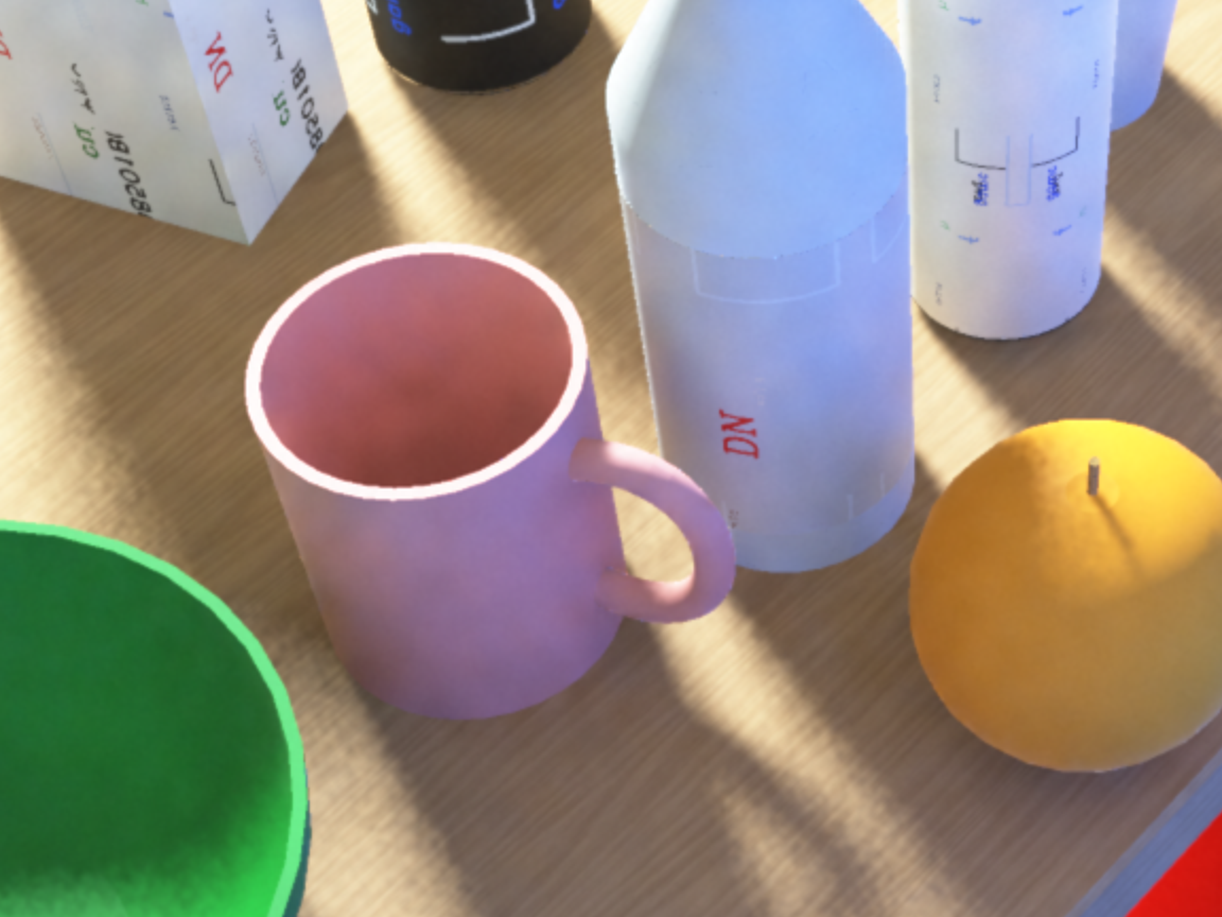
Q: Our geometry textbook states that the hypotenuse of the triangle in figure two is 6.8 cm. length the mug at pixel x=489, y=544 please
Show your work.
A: Distance: about 59.3 cm
Endpoints: (358, 258), (577, 677)
Size in pixels = sqrt((577 - 358)^2 + (677 - 258)^2) = 473 px
Focal length: about 2470 px
Real size = distance * size in pixels / focal length = 59.3 * 473 / 2470 = 11.4 cm
